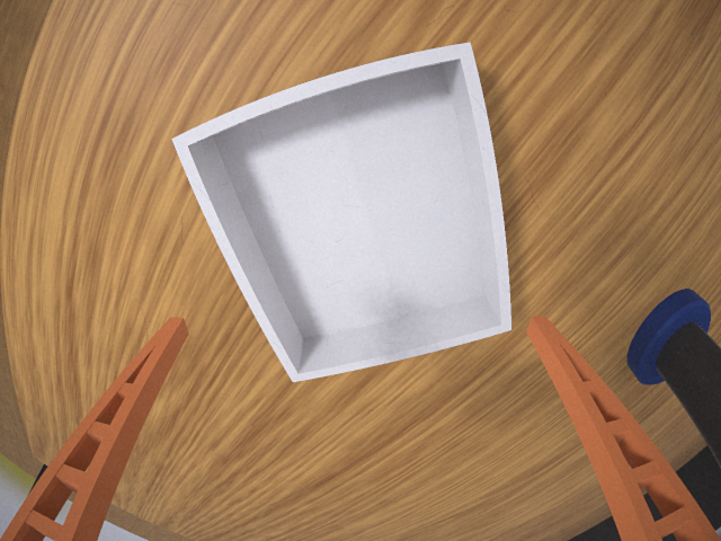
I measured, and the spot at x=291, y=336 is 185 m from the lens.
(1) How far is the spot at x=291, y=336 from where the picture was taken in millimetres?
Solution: About 185 millimeters, going by the photo. Is 185 m a typo?
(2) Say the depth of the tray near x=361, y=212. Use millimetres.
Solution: 166 millimeters.
